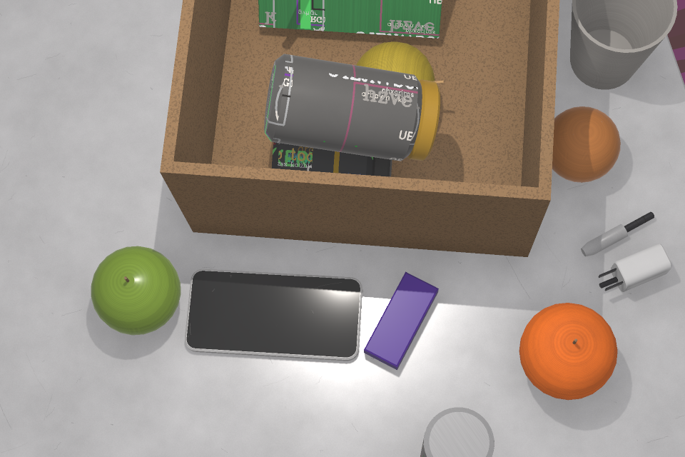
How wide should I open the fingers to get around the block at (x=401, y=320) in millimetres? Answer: 34 millimeters
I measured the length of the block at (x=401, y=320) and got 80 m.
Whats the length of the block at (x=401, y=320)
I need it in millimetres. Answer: Roughly 80 millimeters. The 80 m figure must have the wrong number or unit.
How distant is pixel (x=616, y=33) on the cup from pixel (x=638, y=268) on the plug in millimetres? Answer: 233 millimeters
